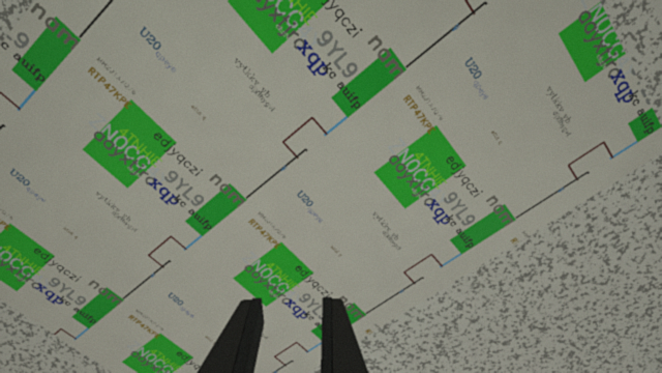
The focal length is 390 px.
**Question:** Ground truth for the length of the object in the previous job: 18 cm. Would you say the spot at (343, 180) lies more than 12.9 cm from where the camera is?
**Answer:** Yes.

